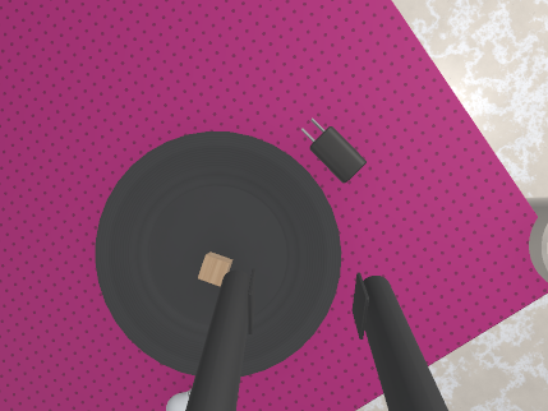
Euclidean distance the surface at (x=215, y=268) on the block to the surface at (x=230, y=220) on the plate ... 51mm.
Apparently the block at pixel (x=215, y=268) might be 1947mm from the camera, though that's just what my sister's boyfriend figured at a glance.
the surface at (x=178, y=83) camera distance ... 367mm.
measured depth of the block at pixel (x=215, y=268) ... 337mm.
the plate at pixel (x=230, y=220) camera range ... 360mm.
